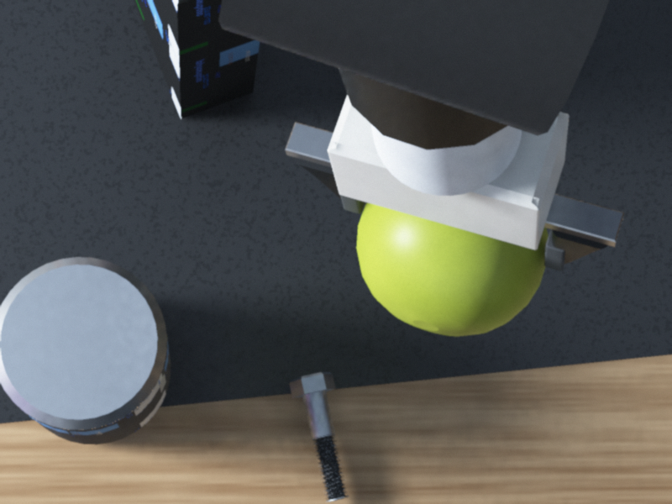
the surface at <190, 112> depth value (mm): 812
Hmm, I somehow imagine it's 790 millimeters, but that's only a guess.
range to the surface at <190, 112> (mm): 812
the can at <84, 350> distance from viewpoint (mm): 682
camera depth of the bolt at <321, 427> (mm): 780
